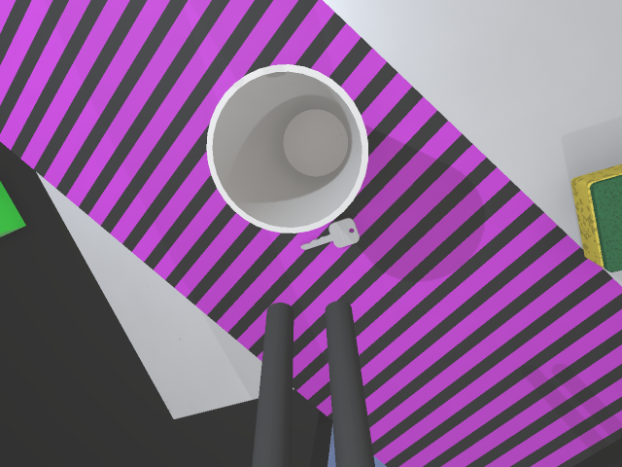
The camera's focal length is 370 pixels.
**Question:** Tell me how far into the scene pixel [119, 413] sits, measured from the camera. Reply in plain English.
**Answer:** Maybe 164.4 centimeters.

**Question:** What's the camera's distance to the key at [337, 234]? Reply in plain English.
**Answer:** I'd estimate 29.7 centimeters.

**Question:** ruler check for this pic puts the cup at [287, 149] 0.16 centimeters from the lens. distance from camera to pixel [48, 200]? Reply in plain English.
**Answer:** Depth: 140.2 centimeters.

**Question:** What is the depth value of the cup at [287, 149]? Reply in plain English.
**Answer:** That 0.16 centimeters doesn't fit this picture. I'd estimate 28.3 centimeters.

